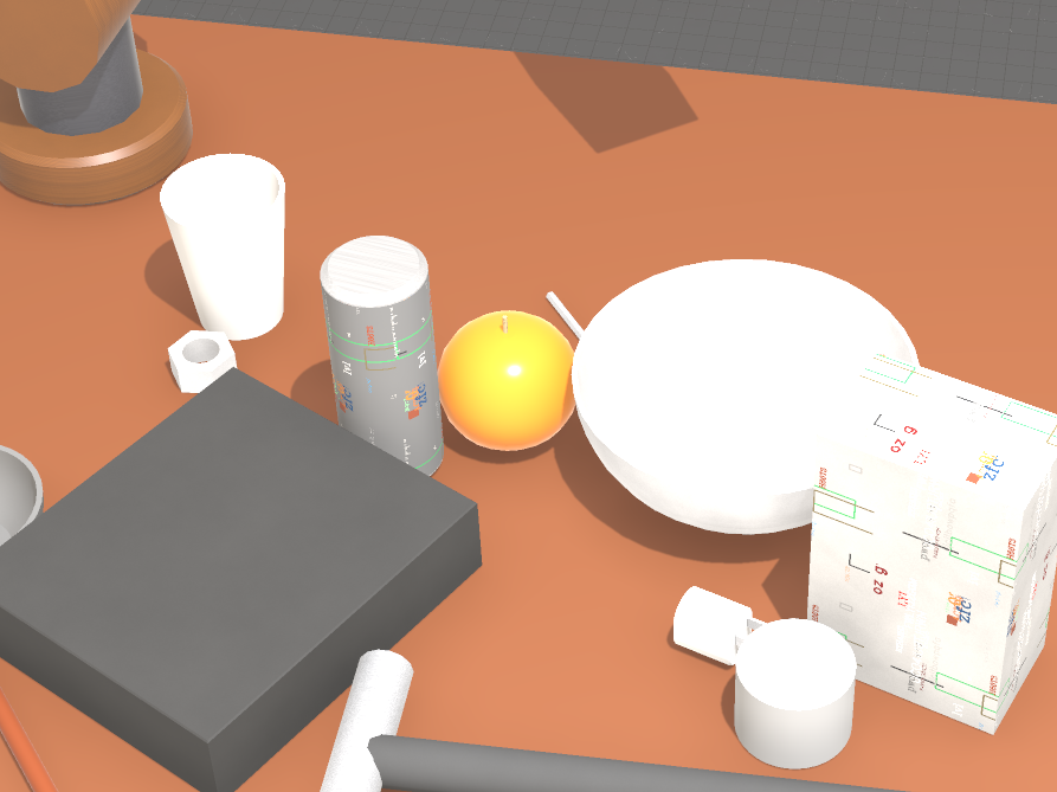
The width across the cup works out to 2 inches.
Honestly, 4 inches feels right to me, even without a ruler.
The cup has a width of 2 inches.
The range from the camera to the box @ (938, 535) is 43 inches.
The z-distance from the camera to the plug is 47 inches.
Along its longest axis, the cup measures 4 inches.
